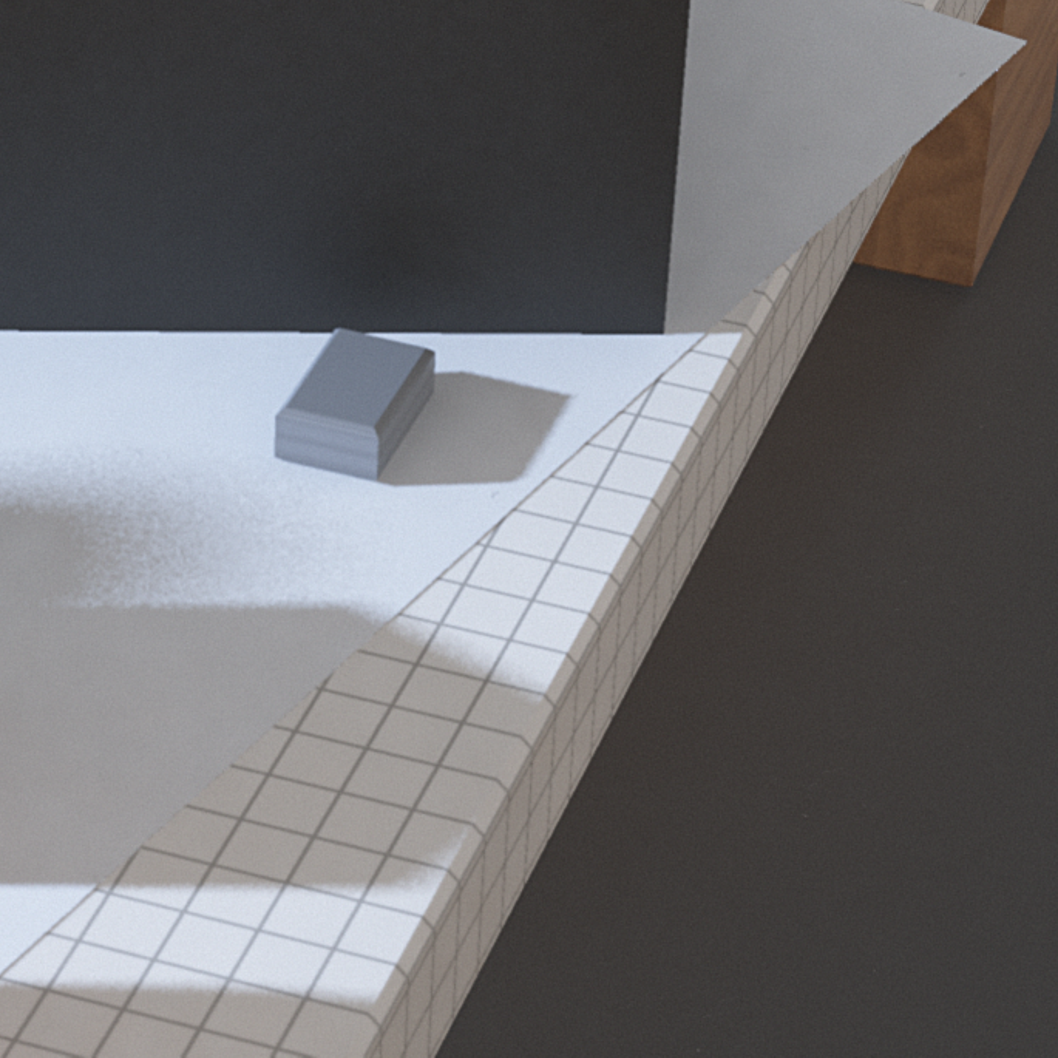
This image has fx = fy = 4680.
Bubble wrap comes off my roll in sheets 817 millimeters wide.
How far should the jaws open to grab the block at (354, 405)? 19 millimeters
